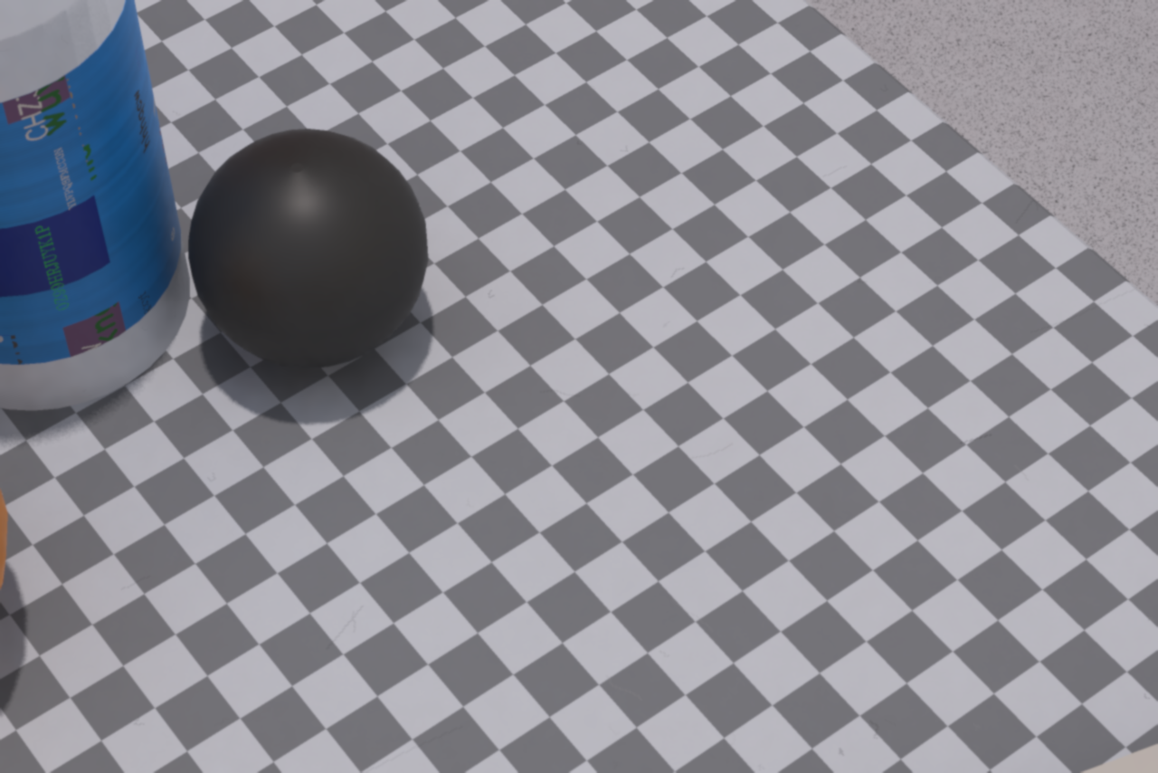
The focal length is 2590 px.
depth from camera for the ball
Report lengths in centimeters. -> 49
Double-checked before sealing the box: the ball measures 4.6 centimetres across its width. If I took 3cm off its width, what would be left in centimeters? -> 1.6
